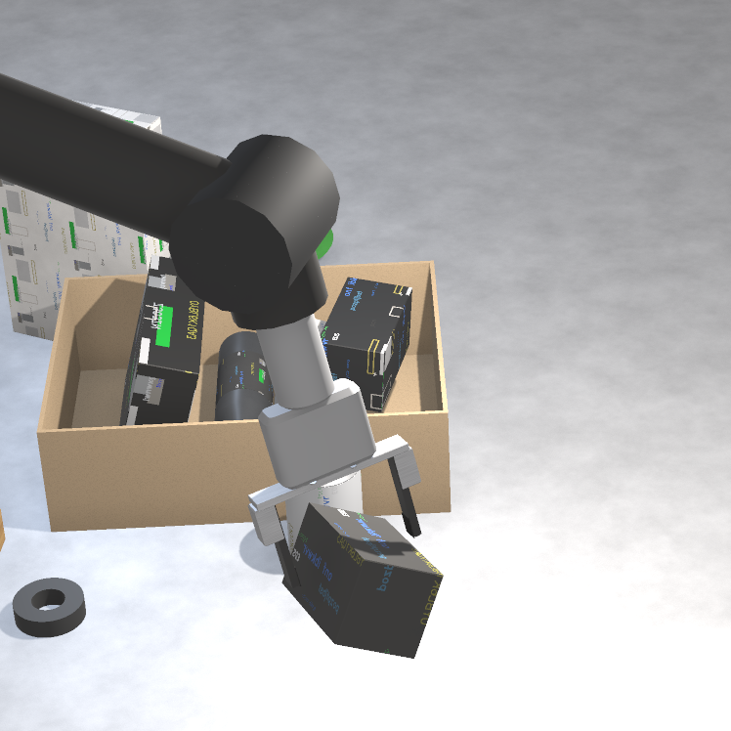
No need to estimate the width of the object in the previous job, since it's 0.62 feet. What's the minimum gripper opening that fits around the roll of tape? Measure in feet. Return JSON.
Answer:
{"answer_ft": 0.2}
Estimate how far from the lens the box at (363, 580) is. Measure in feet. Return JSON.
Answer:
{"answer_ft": 5.6}
